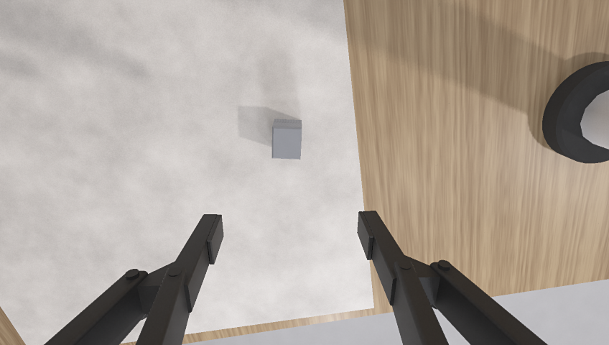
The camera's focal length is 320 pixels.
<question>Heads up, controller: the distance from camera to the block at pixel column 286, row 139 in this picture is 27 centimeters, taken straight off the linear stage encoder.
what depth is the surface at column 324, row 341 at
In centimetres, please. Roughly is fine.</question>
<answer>137 centimeters.</answer>
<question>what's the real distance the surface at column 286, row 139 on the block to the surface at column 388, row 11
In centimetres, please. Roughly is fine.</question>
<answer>13 centimeters.</answer>
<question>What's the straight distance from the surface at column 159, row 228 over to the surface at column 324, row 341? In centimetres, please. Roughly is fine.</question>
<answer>126 centimeters.</answer>
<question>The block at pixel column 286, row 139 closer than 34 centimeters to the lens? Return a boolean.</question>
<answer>True</answer>
